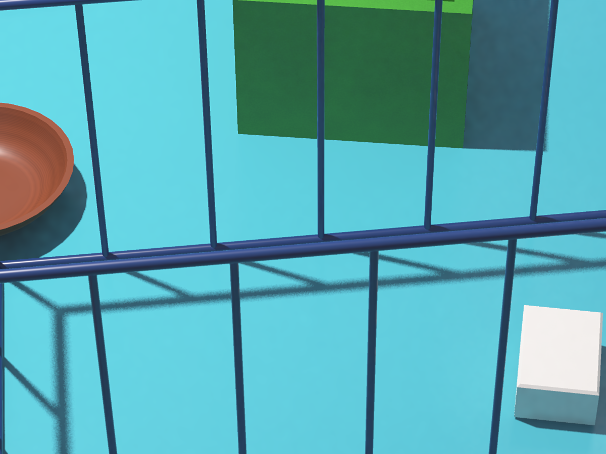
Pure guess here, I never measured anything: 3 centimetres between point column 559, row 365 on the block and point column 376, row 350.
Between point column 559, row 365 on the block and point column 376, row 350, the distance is 7.9 centimetres.
